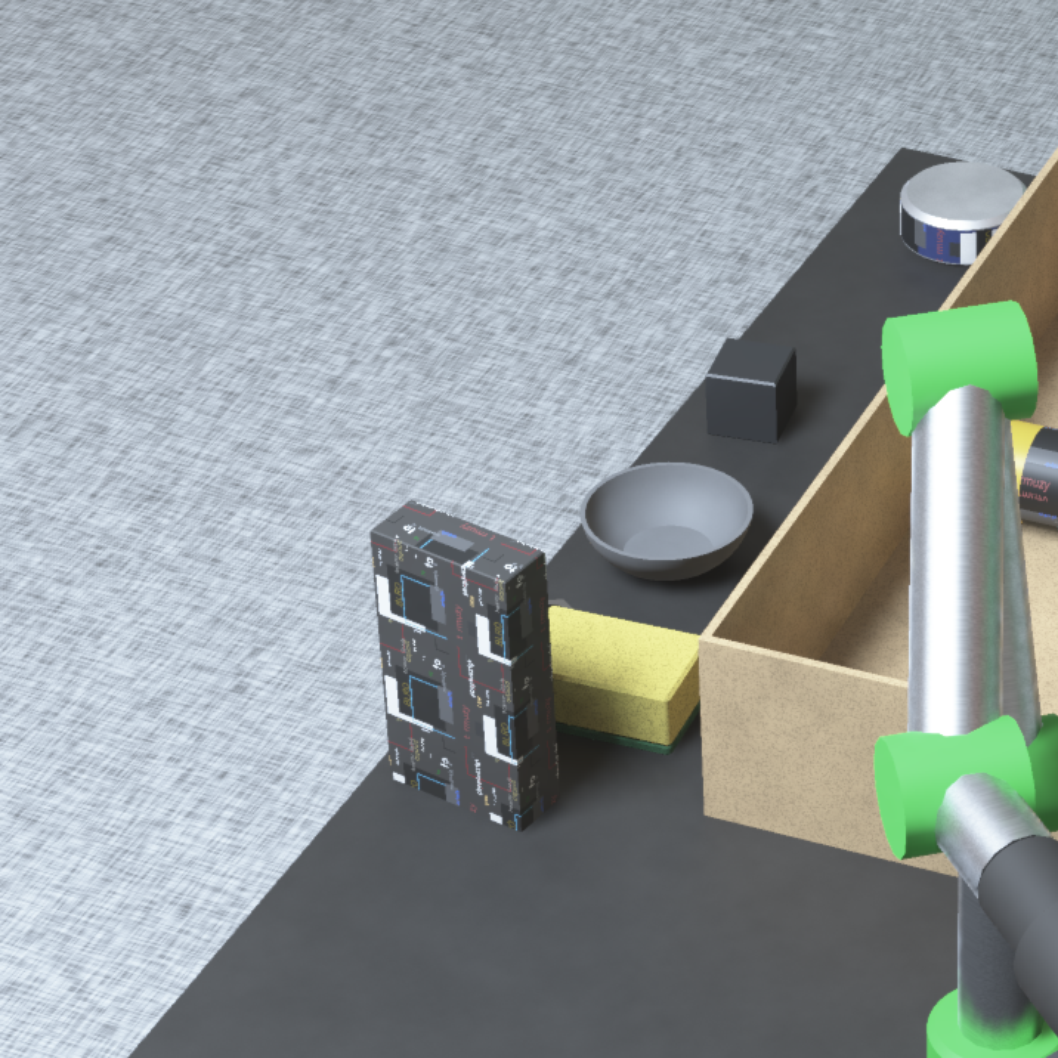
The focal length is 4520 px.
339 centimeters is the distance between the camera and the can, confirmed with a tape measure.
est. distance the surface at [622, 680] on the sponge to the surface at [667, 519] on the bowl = 24 centimeters
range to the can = 339 centimeters
